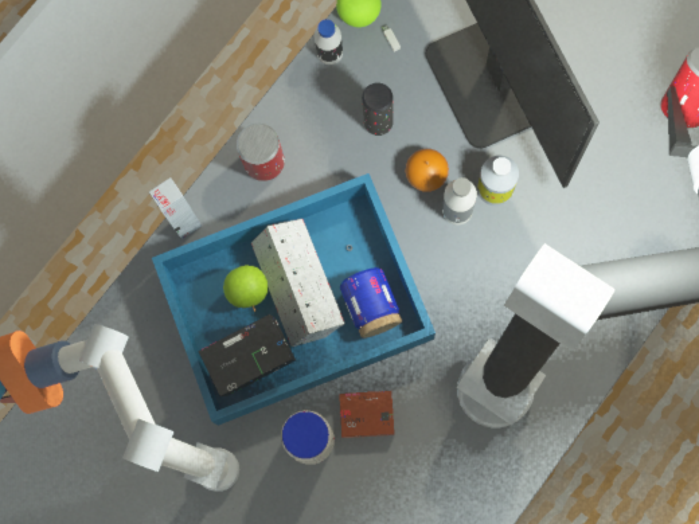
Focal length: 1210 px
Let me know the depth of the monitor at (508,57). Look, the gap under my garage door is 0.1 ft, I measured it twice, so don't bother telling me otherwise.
6.4 ft
